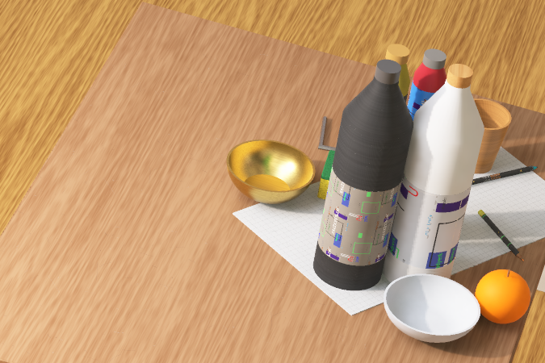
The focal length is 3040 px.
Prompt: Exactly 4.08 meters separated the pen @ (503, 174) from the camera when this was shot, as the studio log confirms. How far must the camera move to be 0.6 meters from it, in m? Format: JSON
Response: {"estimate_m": 3.48}

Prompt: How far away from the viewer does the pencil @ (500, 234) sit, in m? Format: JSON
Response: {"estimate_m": 3.97}

